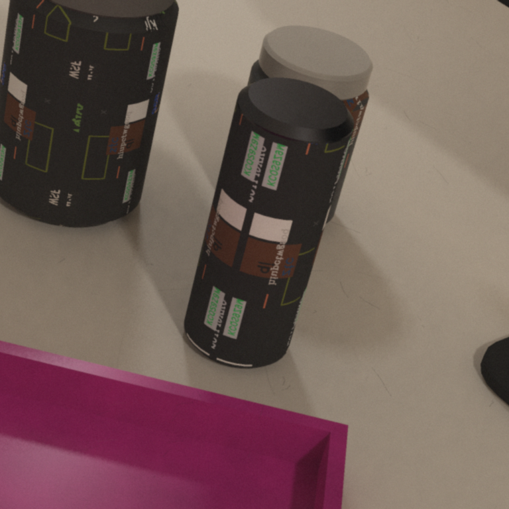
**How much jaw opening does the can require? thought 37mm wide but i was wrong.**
52mm

